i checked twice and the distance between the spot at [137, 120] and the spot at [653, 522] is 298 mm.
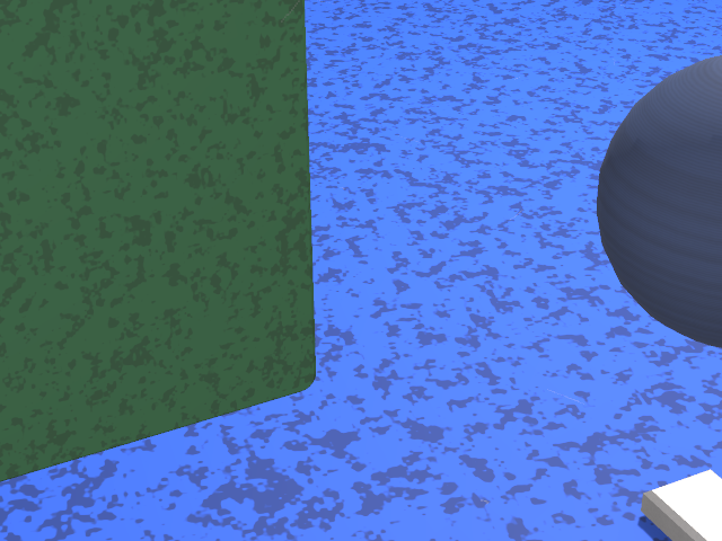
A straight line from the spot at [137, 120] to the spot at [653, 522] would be 298 mm long.
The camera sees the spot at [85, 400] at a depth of 230 mm.
